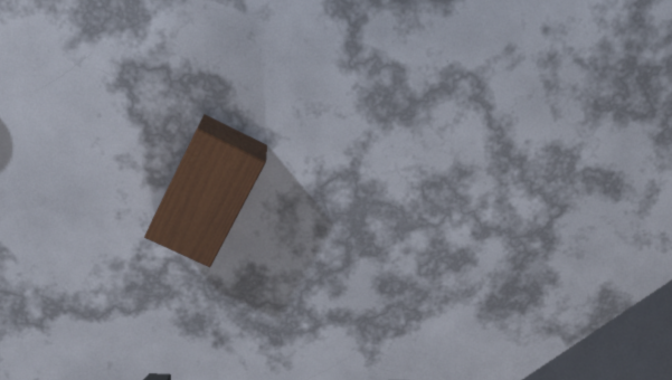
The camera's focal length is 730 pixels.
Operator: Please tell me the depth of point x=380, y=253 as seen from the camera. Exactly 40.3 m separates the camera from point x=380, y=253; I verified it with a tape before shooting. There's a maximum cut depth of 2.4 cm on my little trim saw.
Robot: About 40.3 cm, going by the photo. Is 40.3 m a typo?
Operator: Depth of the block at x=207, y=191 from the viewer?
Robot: About 35 cm.
